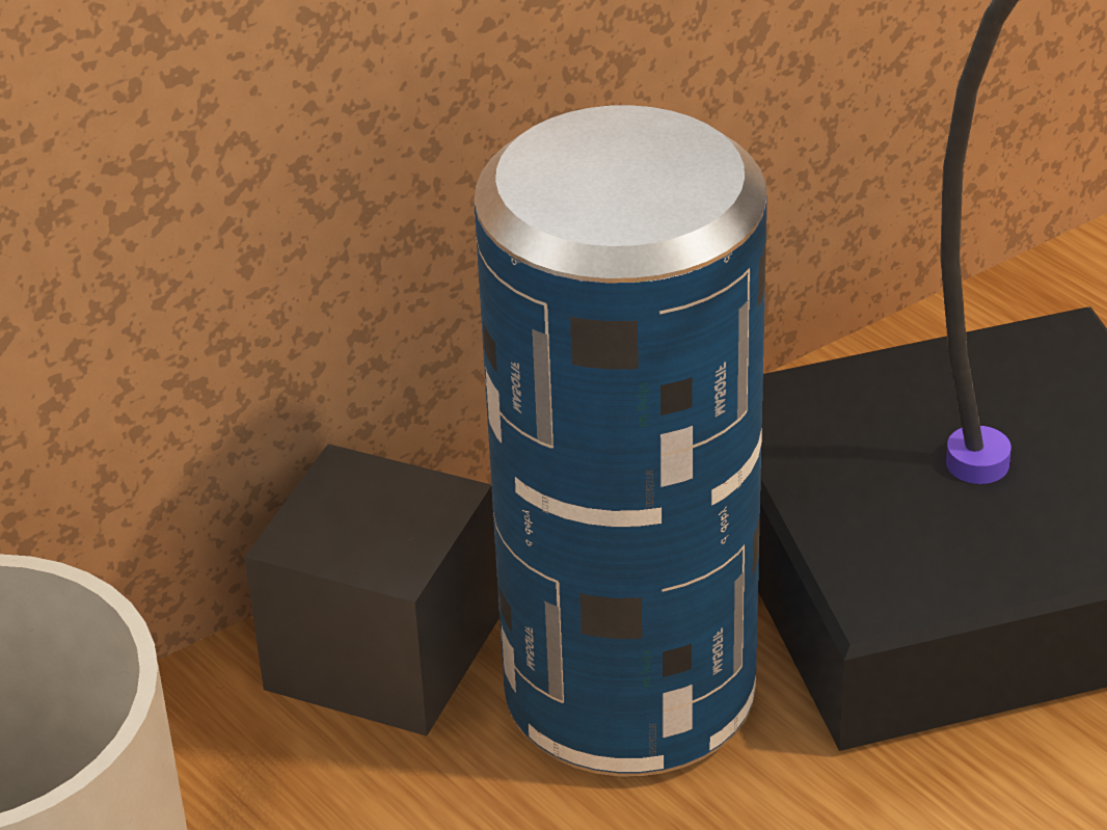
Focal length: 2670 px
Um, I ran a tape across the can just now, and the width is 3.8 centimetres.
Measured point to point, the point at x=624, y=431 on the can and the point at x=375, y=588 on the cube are 5.8 centimetres apart.
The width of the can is 3.8 centimetres.
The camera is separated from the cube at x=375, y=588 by 39.7 centimetres.
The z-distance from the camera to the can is 35.8 centimetres.
